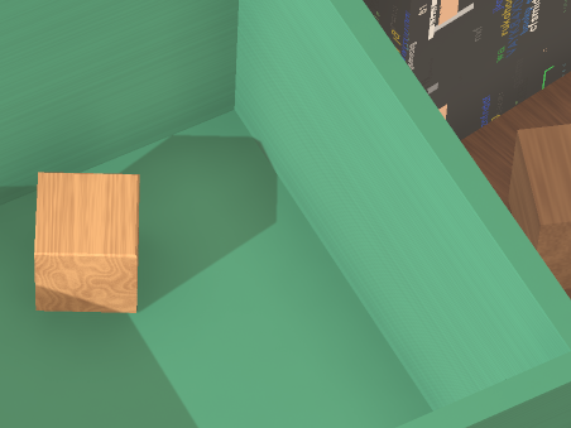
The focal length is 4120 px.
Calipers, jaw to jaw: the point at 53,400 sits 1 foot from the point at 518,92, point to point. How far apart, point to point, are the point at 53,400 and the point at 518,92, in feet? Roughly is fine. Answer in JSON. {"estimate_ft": 1}
